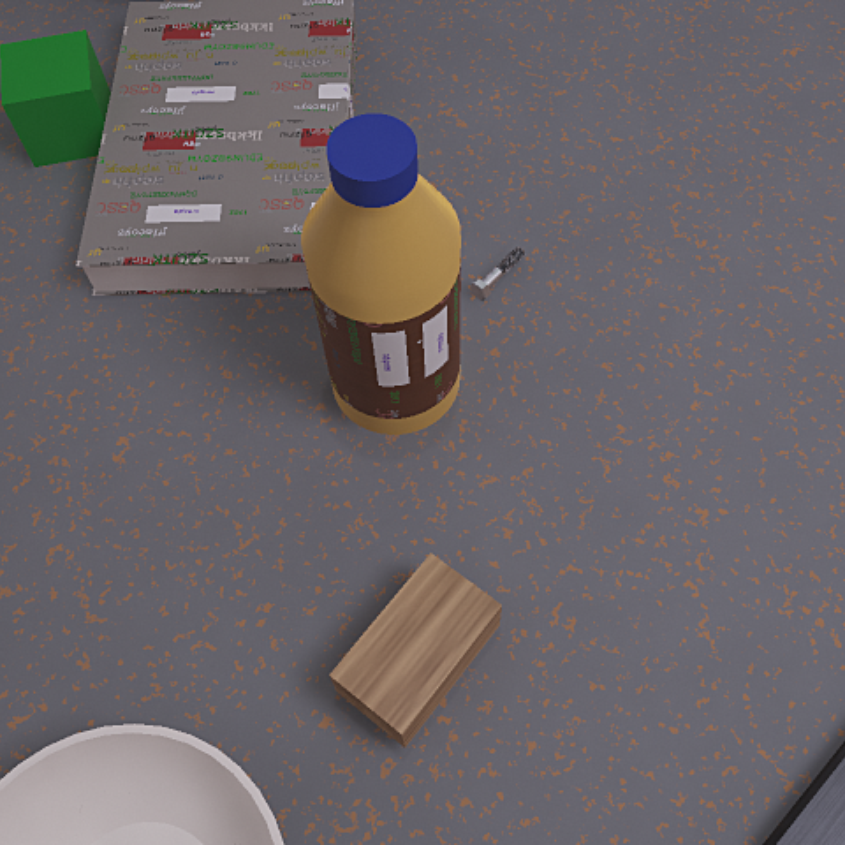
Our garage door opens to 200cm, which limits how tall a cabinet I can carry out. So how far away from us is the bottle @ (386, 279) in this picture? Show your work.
Actual span ≈ 5.6 cm
Endpoints: (308, 273), (460, 273)
Apparent span = 460 − 308 = 152 px
Focal length ≈ 990 px
Distance from the camera = focal length × actual span / apparent span = 990 × 5.6 / 152 = 36.5 cm
